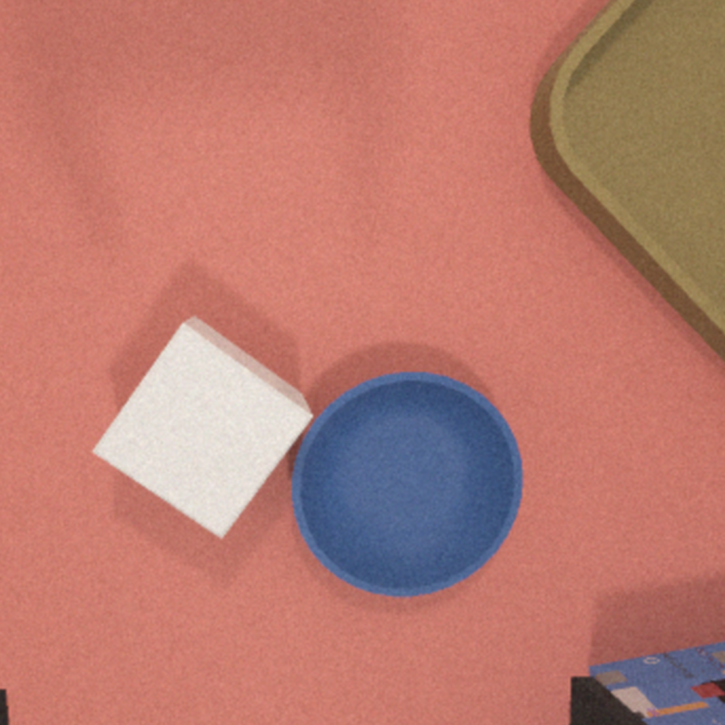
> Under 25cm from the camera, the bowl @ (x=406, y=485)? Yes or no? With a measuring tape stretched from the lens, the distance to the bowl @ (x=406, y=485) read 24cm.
yes
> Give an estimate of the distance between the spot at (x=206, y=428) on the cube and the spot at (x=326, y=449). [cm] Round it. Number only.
5
